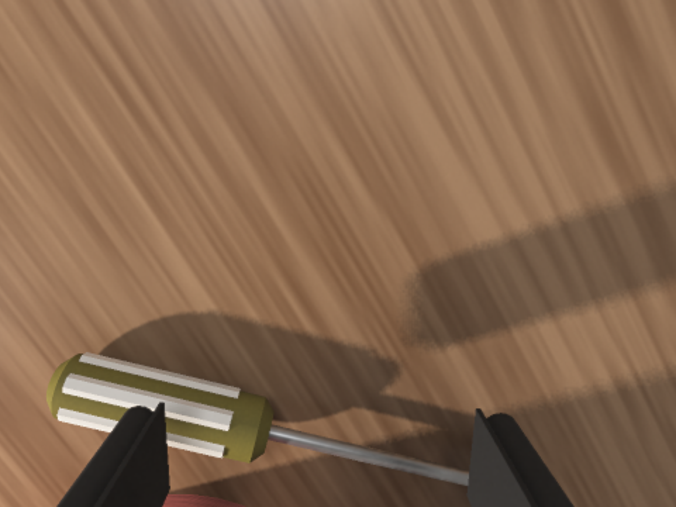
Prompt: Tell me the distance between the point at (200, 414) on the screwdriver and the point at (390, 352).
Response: approximately 5.1 centimetres

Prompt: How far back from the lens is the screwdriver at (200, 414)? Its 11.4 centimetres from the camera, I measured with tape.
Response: 11.4 centimetres

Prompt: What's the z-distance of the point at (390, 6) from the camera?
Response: approximately 10.9 centimetres

